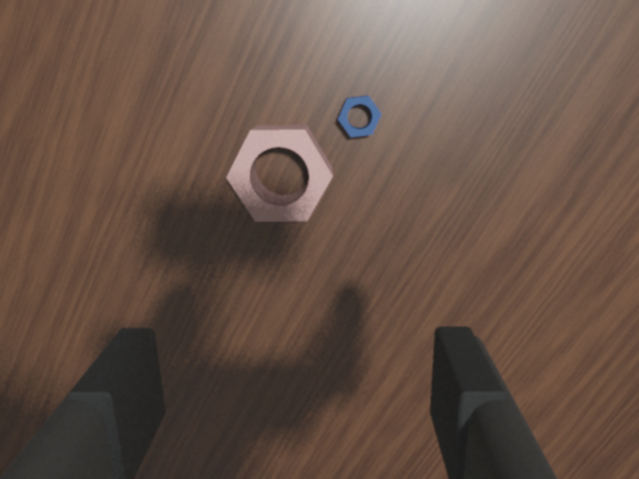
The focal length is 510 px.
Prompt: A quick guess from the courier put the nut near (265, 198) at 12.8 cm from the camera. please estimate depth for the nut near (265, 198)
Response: approx. 22.2 cm

